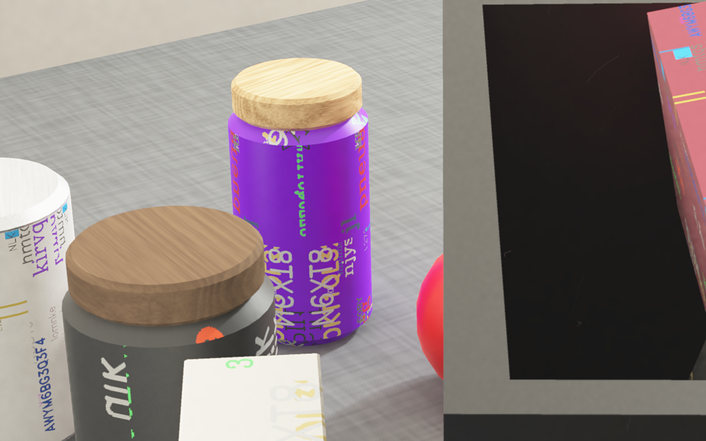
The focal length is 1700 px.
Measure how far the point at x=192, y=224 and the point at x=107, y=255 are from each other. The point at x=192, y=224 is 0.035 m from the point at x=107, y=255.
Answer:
0.035 m
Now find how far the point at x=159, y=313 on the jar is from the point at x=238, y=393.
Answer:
0.102 m
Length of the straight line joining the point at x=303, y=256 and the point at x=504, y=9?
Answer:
0.258 m
